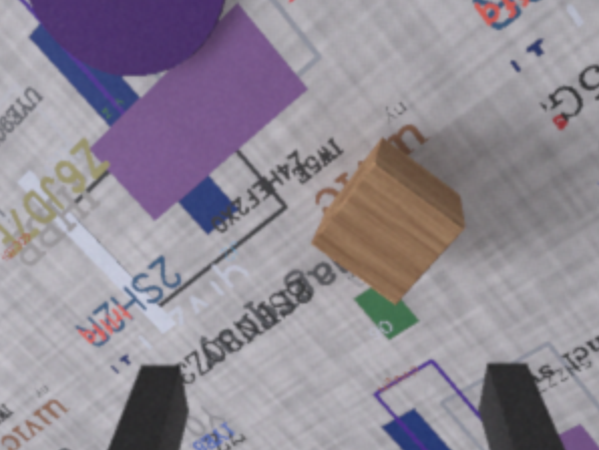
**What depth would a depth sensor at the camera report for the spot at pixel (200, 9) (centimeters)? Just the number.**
24.5

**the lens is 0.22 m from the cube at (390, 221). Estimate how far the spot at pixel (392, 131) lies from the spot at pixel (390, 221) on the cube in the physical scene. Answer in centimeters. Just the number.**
4.7

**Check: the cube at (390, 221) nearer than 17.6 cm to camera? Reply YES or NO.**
NO

